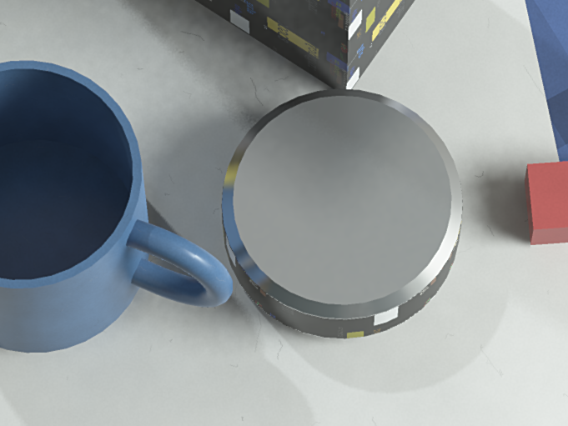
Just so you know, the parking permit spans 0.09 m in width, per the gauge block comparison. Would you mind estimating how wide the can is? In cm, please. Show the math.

Depth ≈ 146.6 cm
Opposite edges: (222, 207), (461, 220)
Size in pixels = √((461 - 222)² + (220 - 207)²) = 239 px
Focal length ≈ 4170 px
True size = depth · size in pixels / focal length = 146.6 · 239 / 4170 = 8.4 cm
